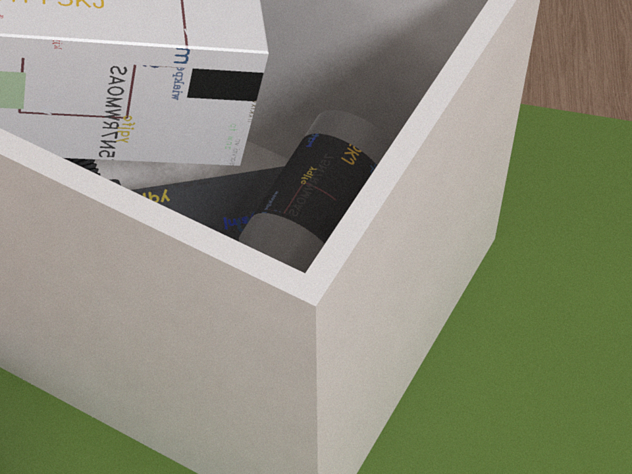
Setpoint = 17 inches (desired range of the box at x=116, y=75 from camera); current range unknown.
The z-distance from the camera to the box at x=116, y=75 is 22.9 inches.
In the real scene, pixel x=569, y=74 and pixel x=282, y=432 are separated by 59.7 inches, point to point.
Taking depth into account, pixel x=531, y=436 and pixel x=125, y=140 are 10 inches apart.
